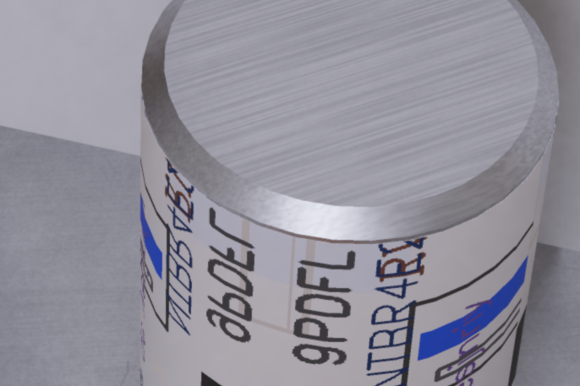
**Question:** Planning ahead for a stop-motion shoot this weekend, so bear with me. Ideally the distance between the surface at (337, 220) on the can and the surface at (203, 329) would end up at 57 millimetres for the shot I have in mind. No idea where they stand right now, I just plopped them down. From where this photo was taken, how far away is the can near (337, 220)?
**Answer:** 503 millimetres

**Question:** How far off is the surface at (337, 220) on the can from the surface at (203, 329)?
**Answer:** 46 millimetres

